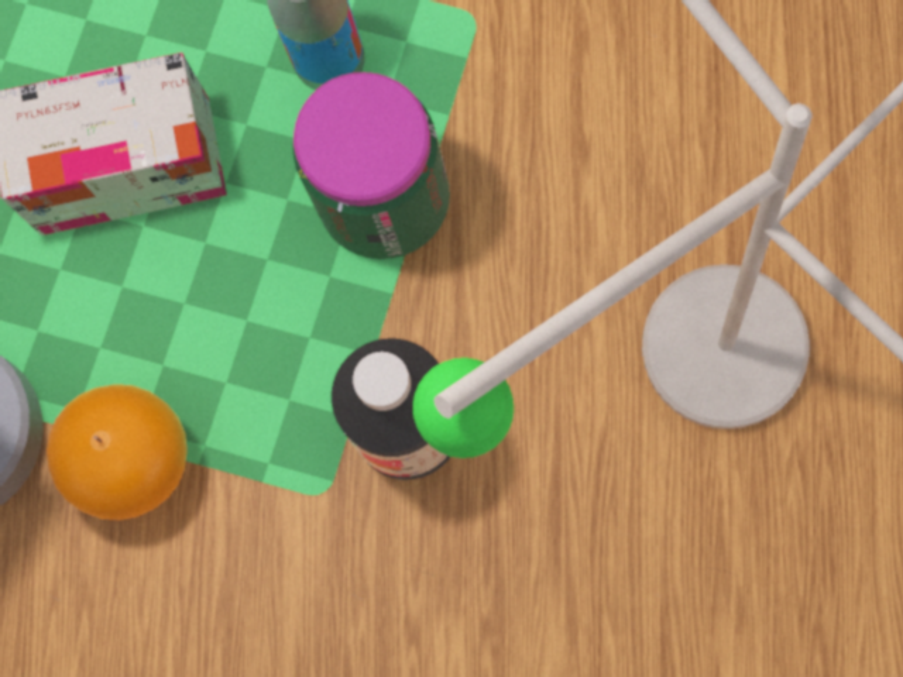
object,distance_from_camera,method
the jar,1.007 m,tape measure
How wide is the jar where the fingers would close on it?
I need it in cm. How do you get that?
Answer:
Depth ≈ 100.7 cm (from the question)
Edges: (309, 197), (434, 134)
Span in the image = √((434 − 309)² + (197 − 134)²) = 140 px
Focal length ≈ 1730 px
Actual span = depth × span in the image ÷ focal length = 100.7 × 140 ÷ 1730 = 8.1 cm
